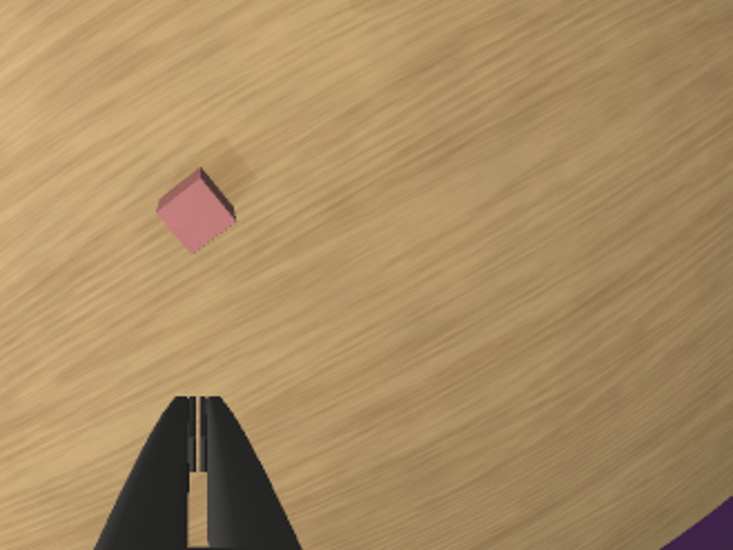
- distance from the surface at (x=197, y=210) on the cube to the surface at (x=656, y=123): 12.1 inches
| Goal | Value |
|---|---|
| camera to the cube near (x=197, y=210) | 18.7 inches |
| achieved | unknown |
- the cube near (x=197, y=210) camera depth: 10.1 inches
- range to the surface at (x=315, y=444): 14.4 inches
